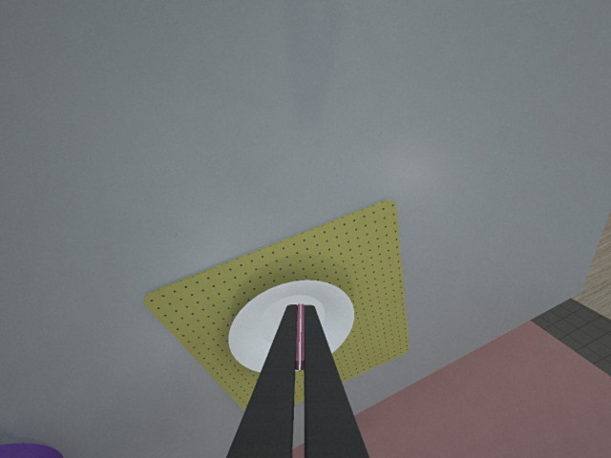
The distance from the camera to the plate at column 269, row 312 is 248 mm.
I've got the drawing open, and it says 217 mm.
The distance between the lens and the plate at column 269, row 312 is 217 mm.
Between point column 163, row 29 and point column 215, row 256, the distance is 144 mm.
